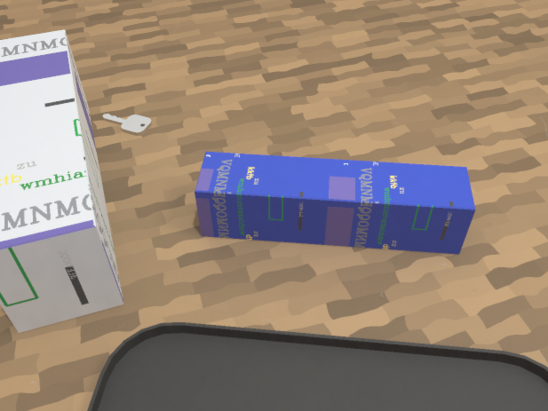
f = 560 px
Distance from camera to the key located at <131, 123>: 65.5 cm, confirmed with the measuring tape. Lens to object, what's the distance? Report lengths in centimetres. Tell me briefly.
65.5 cm from the camera.
